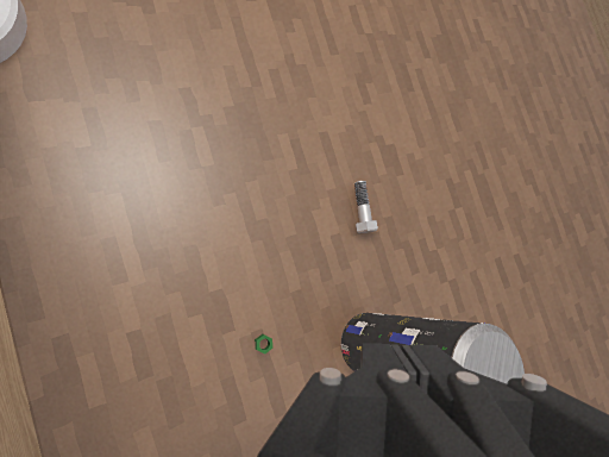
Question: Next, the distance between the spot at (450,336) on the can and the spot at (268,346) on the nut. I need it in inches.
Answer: The spot at (450,336) on the can and the spot at (268,346) on the nut are 5.5 in apart.

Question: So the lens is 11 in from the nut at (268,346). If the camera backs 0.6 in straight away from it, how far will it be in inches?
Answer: Going by the figure you gave, it's 11.6 in.

